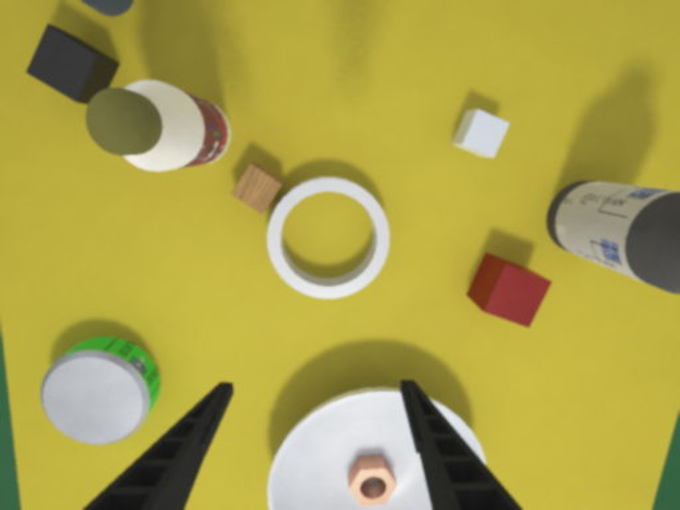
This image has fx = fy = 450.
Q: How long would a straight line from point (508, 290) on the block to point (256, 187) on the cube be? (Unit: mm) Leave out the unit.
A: 208
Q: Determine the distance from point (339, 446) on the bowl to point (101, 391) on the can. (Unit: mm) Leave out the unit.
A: 210
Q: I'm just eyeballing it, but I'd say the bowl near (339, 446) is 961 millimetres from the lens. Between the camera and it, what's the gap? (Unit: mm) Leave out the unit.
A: 415
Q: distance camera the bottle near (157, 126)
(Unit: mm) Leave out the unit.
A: 210
